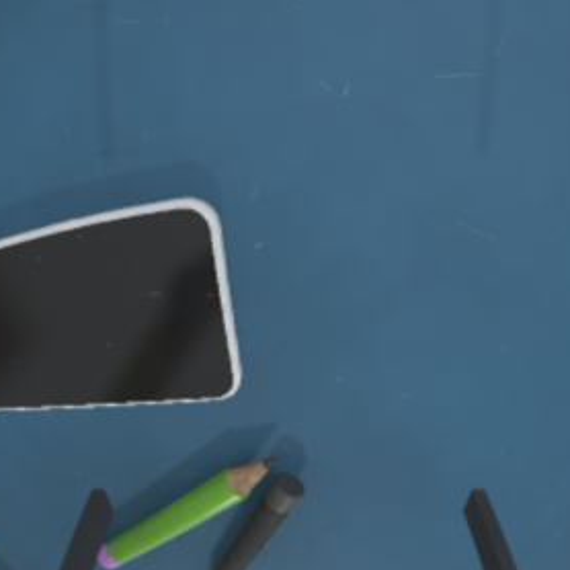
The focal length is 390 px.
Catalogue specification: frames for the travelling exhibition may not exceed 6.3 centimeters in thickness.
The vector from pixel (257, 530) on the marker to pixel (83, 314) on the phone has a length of 13 centimeters.
